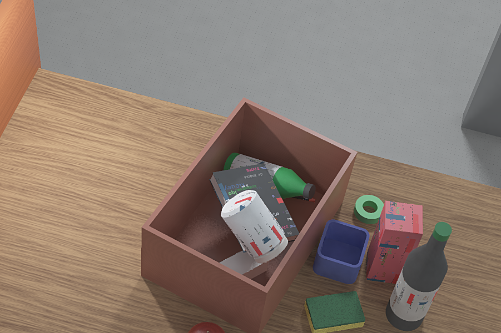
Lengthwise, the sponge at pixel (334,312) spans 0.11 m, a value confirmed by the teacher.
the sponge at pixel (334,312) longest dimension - 0.11 m
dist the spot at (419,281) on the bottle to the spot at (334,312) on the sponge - 0.2 m
